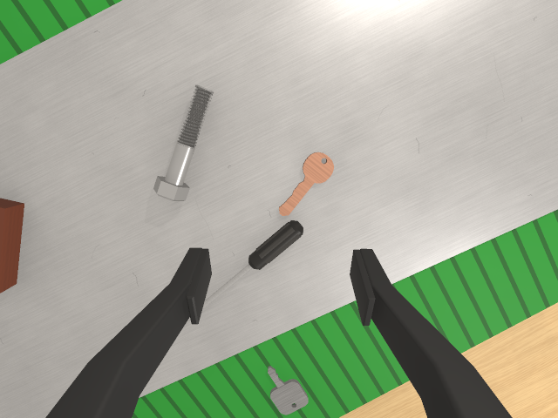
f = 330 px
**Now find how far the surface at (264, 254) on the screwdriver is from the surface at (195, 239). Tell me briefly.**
My estimate is 5cm.

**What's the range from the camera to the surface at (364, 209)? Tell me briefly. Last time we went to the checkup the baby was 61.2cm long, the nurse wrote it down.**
About 23cm.

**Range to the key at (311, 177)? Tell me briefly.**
It's about 22.1cm away.

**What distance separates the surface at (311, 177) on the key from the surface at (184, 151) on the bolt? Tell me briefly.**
I'd say 8.3cm.

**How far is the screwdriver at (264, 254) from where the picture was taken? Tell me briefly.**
Roughly 22cm.

